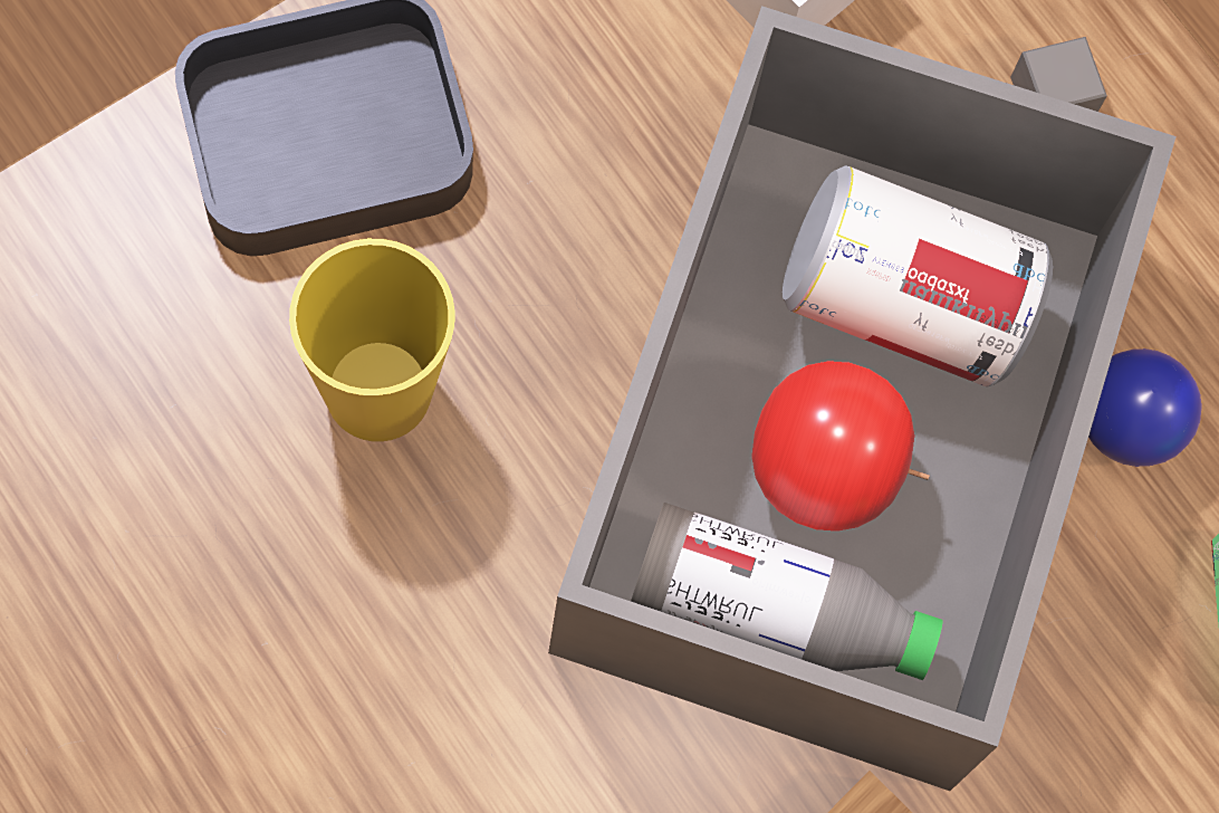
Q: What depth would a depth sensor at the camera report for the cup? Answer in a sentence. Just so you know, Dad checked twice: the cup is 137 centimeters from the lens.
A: The camera is separated from the cup by 137 centimeters.
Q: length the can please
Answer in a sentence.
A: Along its longest axis, the can measures 12 centimeters.
